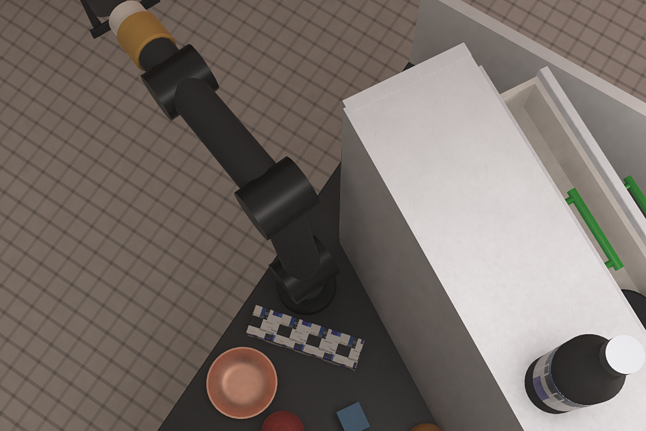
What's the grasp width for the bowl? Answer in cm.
11.6 cm
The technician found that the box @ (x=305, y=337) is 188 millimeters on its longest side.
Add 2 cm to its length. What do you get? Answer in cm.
20.8 cm
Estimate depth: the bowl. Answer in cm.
147.3 cm
